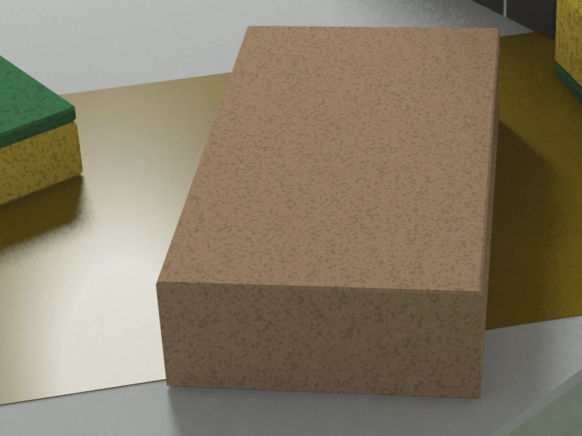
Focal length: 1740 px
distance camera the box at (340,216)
21.9 inches
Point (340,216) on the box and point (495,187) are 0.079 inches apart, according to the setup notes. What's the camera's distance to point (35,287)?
23.7 inches
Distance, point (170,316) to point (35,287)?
3.4 inches
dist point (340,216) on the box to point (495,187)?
About 4.2 inches, going by the photo. Is 0.079 inches a typo?
